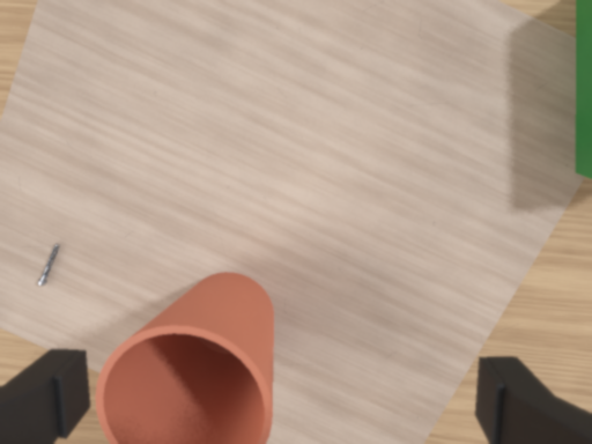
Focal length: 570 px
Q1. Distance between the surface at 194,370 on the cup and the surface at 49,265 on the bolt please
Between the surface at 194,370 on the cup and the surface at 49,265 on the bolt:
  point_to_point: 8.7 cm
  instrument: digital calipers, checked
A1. 8.7 cm.

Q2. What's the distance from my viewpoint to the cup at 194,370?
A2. 25.5 cm.

